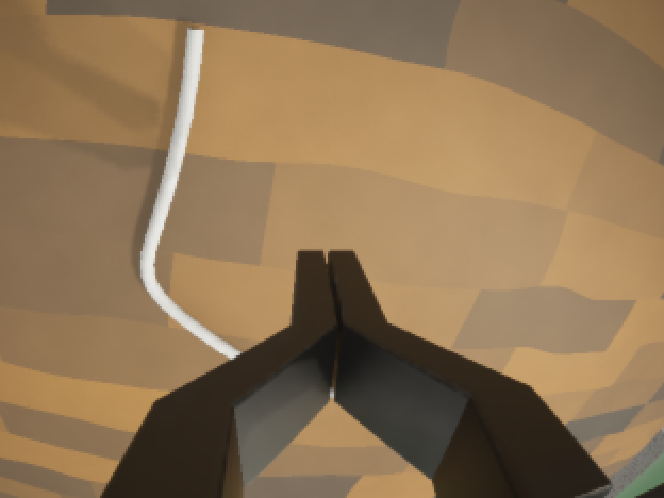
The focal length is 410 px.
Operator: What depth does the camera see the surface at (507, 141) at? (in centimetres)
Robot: roughly 13.9cm
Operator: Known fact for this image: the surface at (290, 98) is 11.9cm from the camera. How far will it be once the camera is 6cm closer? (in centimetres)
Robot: 5.9cm
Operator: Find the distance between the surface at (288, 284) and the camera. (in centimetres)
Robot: roughly 15.4cm
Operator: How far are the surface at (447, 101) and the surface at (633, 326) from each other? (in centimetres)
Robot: roughly 21.4cm
